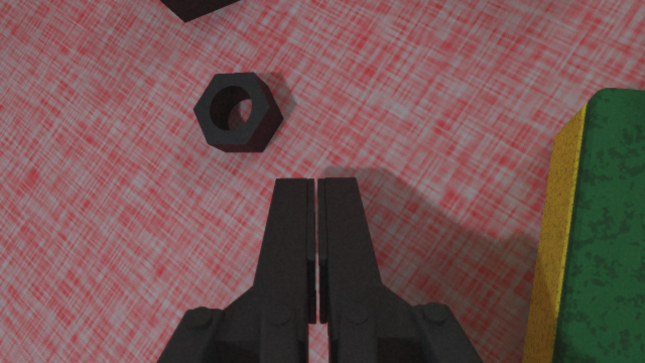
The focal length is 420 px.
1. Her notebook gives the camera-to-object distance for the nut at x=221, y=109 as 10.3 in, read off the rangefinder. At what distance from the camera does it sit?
10.3 in
